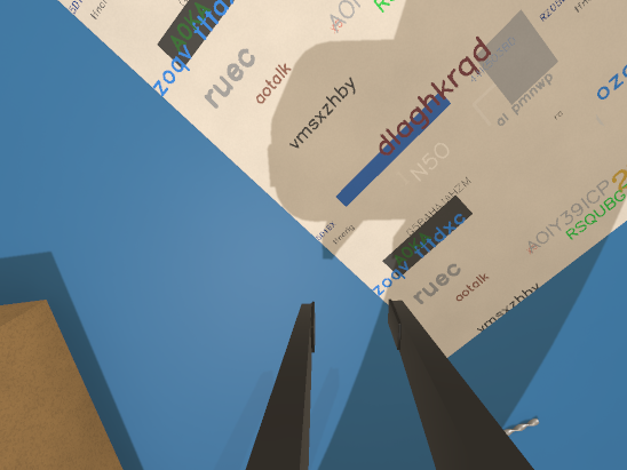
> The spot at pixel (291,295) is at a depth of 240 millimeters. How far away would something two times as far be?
480 millimeters
